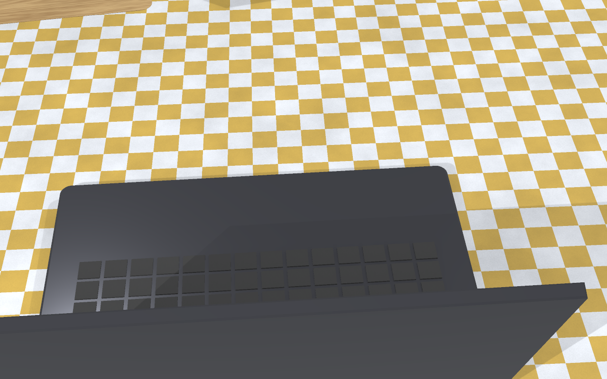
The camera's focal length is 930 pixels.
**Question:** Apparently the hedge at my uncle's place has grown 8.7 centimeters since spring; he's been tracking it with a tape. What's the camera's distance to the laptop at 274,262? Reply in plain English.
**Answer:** 67.9 centimeters or so.

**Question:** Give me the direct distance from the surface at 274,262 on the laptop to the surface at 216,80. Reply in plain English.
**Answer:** approx 24.2 centimeters

